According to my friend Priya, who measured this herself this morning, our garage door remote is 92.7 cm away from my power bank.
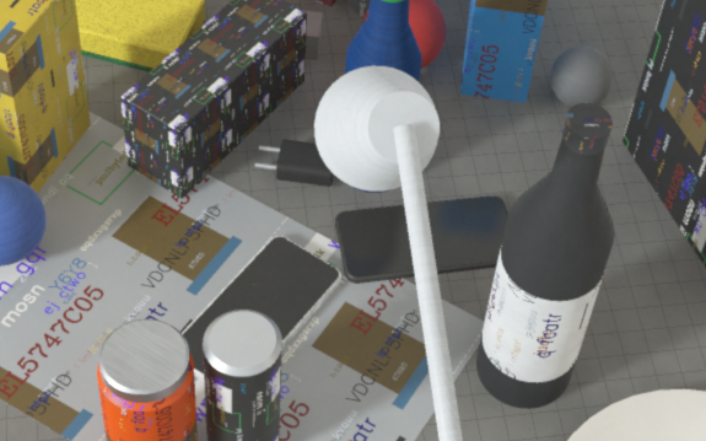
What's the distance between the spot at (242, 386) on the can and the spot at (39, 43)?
around 32.2 cm
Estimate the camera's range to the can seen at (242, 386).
around 103.9 cm
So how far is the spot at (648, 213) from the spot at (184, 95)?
around 40.6 cm
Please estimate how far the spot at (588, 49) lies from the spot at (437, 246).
around 23.7 cm
